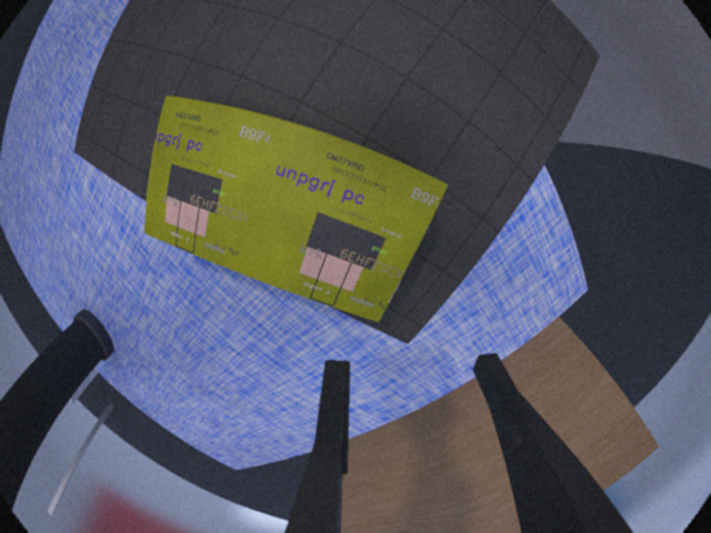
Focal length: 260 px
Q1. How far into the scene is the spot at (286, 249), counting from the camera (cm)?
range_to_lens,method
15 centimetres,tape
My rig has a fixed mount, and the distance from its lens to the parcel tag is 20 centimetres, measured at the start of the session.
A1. From what you told me, 15 centimetres.

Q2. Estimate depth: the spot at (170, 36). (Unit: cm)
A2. It's 12.1 centimetres away.

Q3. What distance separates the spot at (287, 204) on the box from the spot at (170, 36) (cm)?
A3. Straight line: 20.5 centimetres.

